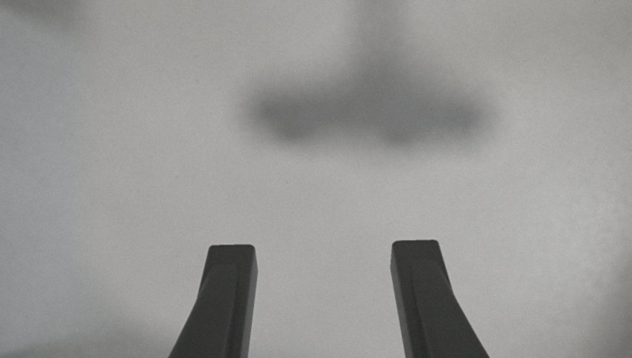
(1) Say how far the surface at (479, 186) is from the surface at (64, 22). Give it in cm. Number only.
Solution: 11.6
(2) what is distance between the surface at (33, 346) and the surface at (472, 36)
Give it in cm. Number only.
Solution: 17.1
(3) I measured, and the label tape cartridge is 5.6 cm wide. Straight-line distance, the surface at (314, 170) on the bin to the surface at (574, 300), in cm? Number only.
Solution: 8.5
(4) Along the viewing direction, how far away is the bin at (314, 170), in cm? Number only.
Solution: 14.1
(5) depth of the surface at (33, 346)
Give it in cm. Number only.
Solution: 17.8
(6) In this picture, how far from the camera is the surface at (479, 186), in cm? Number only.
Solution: 13.9
